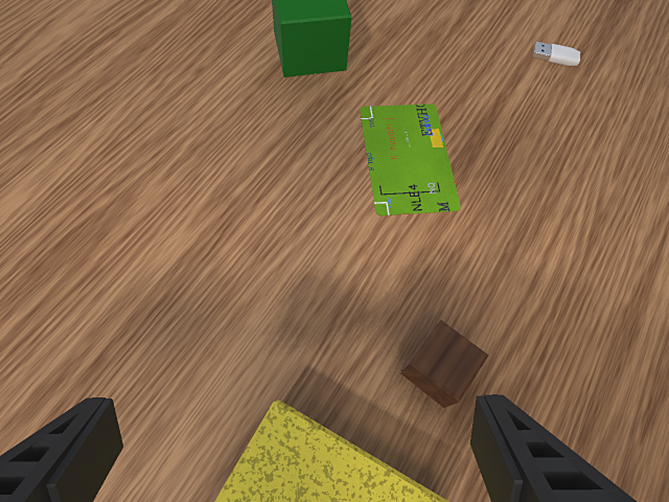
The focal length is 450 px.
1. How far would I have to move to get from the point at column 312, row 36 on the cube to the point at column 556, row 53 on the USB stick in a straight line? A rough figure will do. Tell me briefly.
Around 18 cm.
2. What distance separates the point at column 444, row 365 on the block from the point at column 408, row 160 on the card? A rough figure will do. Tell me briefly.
They're about 14 cm apart.
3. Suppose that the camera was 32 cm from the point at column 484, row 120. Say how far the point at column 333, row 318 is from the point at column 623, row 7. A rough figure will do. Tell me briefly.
36 cm
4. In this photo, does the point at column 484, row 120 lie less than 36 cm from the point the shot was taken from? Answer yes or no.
yes
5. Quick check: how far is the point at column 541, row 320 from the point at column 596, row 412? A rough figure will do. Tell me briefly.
Straight line: 5 cm.
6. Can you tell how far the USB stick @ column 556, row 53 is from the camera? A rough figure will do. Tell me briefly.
34 cm.
